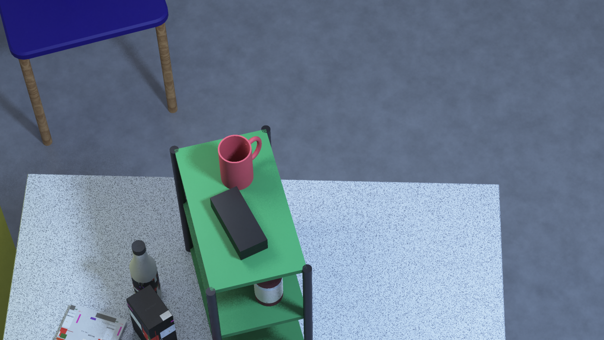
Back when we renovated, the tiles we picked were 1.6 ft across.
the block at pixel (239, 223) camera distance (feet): 10
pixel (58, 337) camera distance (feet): 11
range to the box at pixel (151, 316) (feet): 11
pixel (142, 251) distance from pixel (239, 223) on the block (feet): 1
